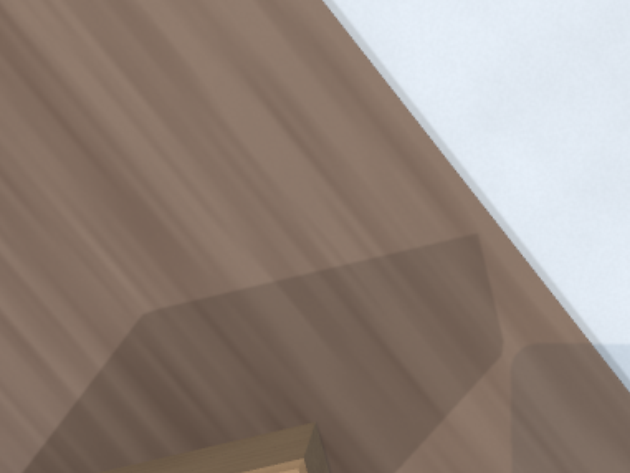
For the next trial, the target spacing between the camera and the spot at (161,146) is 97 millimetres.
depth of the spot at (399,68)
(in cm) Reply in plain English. Approximately 24.9 centimeters.
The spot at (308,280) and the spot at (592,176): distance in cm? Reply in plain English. That's roughly 6.4 centimeters.
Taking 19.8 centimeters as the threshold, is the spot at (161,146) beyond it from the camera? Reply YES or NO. YES
